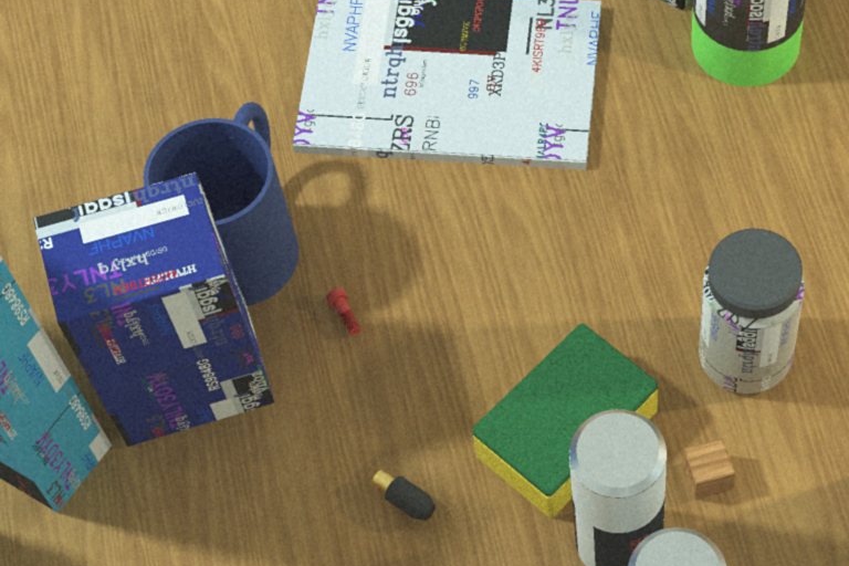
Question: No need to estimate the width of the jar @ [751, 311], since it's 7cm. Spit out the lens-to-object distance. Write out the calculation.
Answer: Physical size ≈ 7.0 cm (your figure)
Endpoints: (702, 305), (799, 316)
Size in pixels = √((799 − 702)² + (316 − 305)²) = 98 px
Focal length ≈ 1880 px
Depth = focal length × physical size ÷ size in pixels = 1880 × 7.0 ÷ 98 = 134.3 cm
